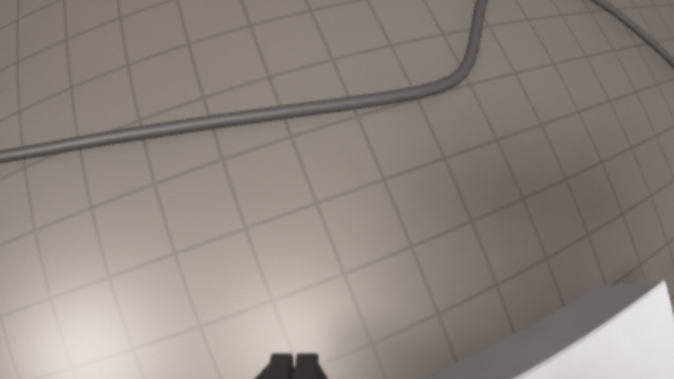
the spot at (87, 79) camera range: 13.2 cm
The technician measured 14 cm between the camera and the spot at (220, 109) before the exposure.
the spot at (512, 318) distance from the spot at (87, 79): 17.8 cm
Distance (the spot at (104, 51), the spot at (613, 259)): 21.9 cm
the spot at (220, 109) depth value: 14 cm
